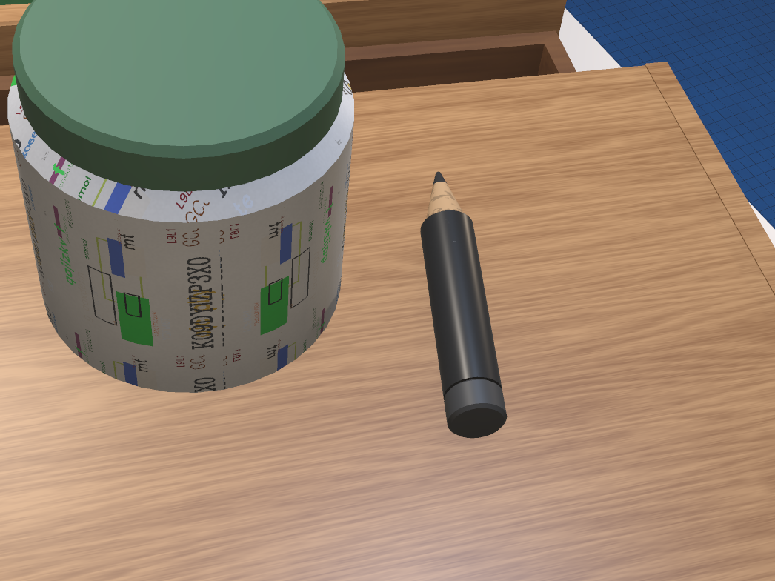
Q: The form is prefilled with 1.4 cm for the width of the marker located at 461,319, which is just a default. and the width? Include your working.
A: Distance ≈ 38.1 cm
Endpoints: (431, 308), (486, 300)
Size in pixels = √((486 - 431)² + (308 - 300)²) = 56 px
Focal length ≈ 1270 px
Physical size = distance · size in pixels / focal length = 38.1 · 56 / 1270 = 1.7 cm
